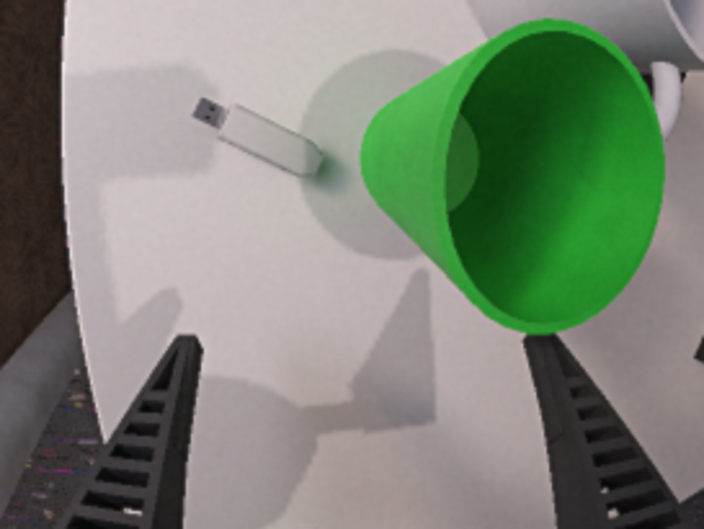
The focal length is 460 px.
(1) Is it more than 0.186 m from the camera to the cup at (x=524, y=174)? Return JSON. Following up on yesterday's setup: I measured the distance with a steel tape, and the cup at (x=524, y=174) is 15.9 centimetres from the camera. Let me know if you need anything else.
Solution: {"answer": false}
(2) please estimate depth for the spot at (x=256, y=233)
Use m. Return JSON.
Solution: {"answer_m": 0.17}
